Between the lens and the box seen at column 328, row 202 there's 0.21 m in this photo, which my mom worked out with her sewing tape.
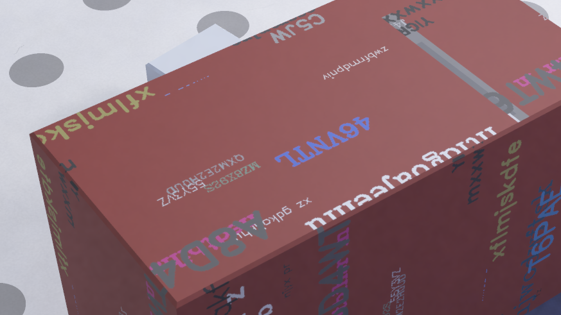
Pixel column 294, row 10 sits 0.359 m from the camera.
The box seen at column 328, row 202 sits 0.21 m from the camera.
